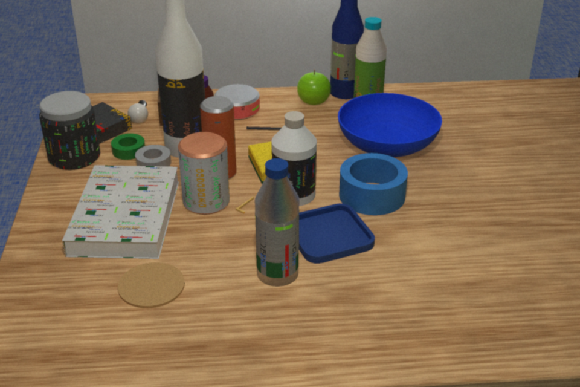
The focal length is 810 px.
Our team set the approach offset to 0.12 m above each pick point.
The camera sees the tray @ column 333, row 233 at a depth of 1.22 m.
